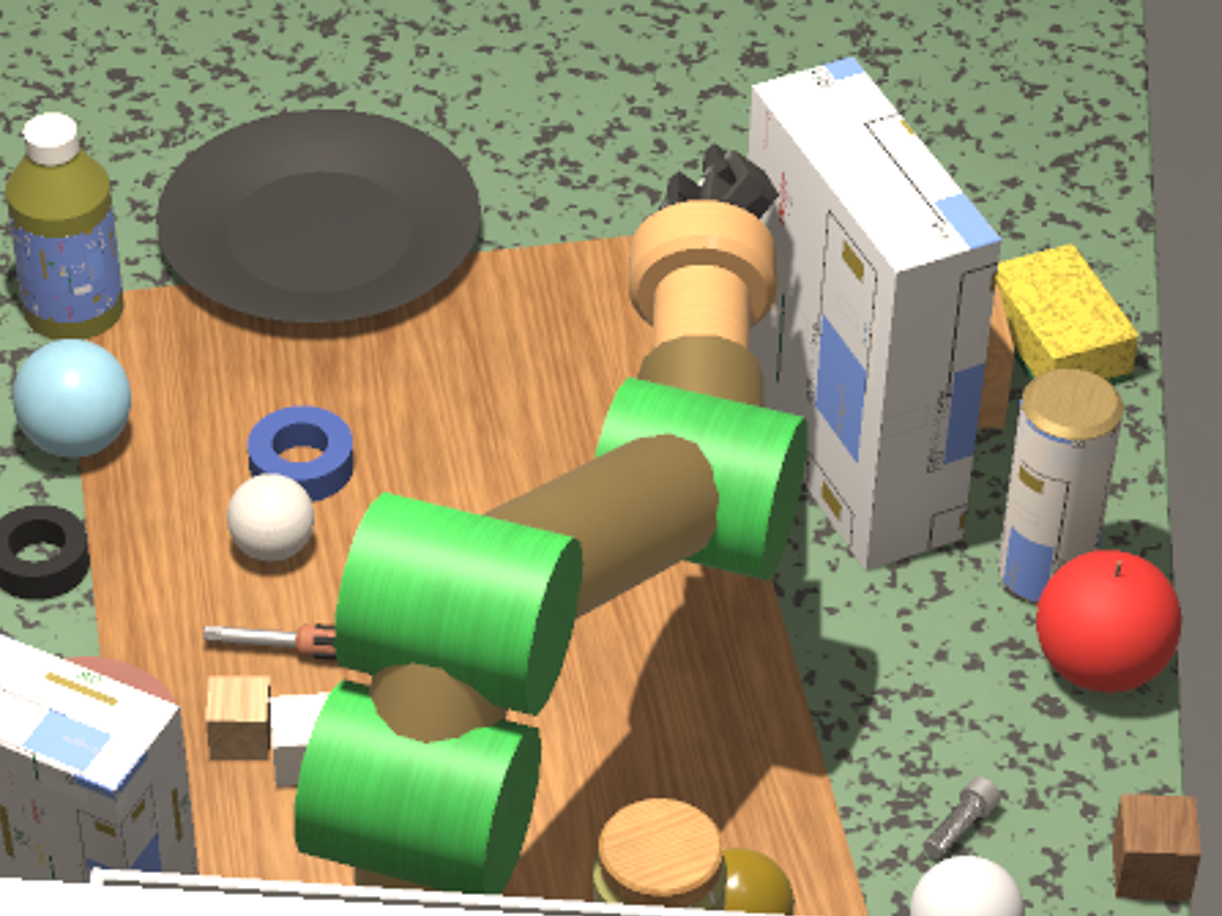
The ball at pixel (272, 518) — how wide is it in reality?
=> 0.05 meters
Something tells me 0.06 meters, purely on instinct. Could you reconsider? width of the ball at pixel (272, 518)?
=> 0.05 meters
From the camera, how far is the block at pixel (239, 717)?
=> 1.8 meters
